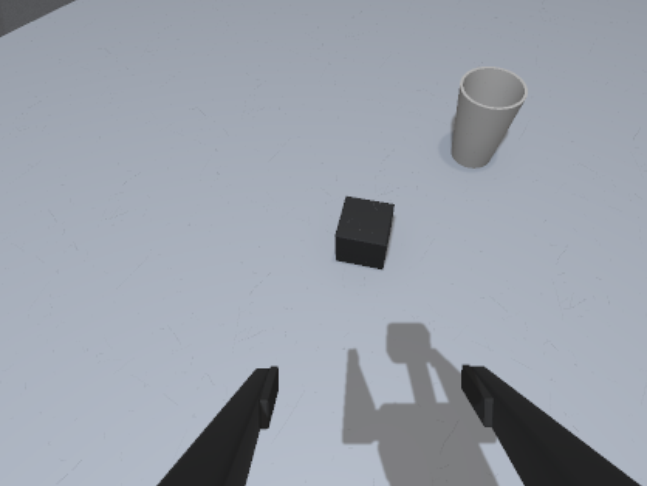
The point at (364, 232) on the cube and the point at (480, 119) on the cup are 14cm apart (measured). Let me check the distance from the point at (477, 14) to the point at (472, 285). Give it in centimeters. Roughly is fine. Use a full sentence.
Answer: Measured point to point, the point at (477, 14) and the point at (472, 285) are 40cm apart.
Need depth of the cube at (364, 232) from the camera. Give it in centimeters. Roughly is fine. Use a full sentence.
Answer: The distance from the camera to the cube at (364, 232) is 34cm.
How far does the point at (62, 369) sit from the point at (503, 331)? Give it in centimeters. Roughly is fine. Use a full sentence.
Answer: Measured in 3D, the distance from the point at (503, 331) to the point at (62, 369) is 33cm.
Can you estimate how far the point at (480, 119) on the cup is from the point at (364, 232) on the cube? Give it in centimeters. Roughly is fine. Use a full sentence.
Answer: The distance from the point at (364, 232) on the cube to the point at (480, 119) on the cup is 14cm.
